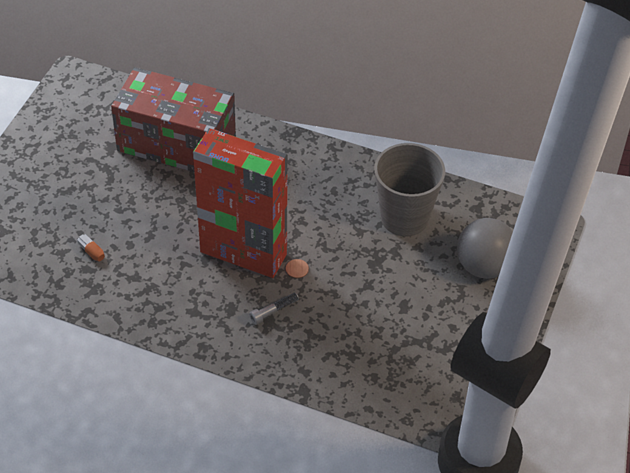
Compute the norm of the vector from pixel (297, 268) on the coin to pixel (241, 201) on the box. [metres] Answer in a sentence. My estimate is 0.13m.
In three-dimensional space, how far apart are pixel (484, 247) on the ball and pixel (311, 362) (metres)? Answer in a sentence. It's about 0.22m.
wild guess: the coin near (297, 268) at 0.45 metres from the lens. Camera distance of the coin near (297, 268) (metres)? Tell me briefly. Depth: 1.59m.
